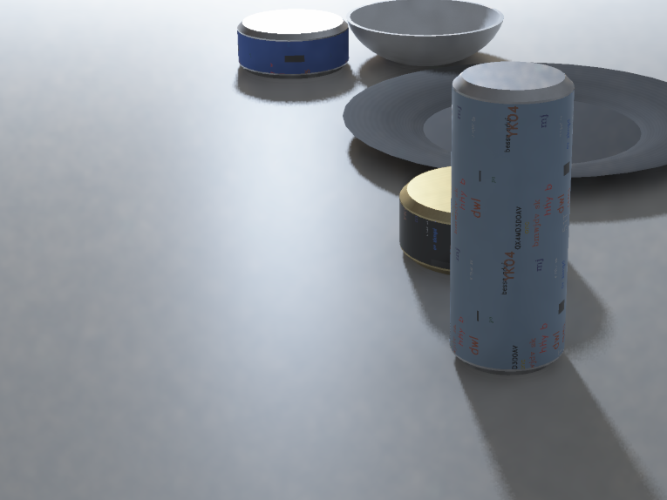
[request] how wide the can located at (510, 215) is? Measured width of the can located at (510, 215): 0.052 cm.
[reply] I think there's been a mix-up: it looks like 0.052 m, not 0.052 cm.
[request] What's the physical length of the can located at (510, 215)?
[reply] ~0.14 m.
